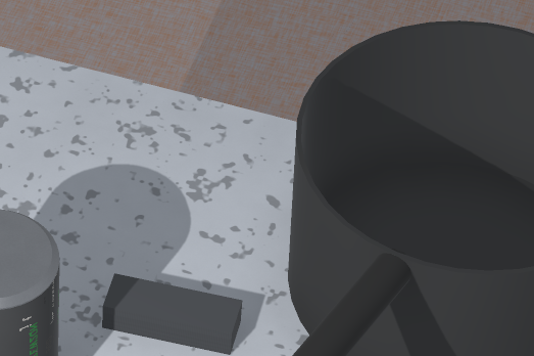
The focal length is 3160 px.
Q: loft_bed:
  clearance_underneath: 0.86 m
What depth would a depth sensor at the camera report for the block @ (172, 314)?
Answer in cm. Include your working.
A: Actual size ≈ 7.8 cm
Endpoints: (105, 299), (238, 328)
Apparent size = √((238 - 105)² + (328 - 299)²) = 136 px
Distance from the camera = focal length · actual size / apparent size = 3160 · 7.8 / 136 = 181.2 cm
